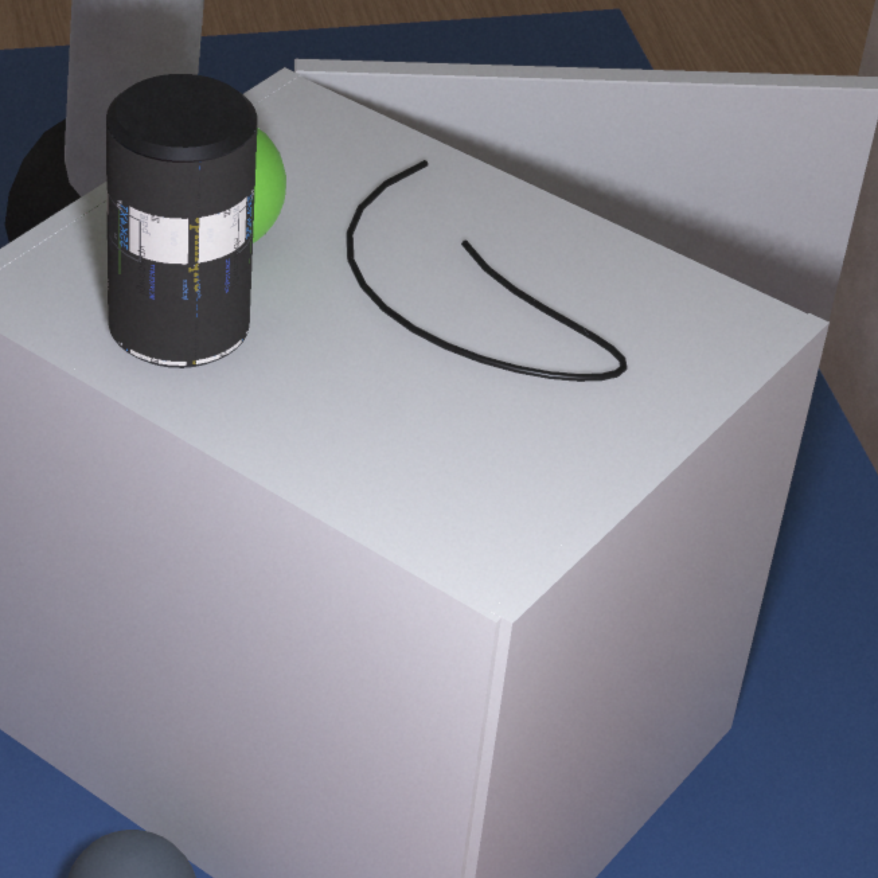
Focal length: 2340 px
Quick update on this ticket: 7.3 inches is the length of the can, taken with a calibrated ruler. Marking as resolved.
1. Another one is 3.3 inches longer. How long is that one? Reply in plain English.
Going by the figure you gave, it's 10.6 inches.
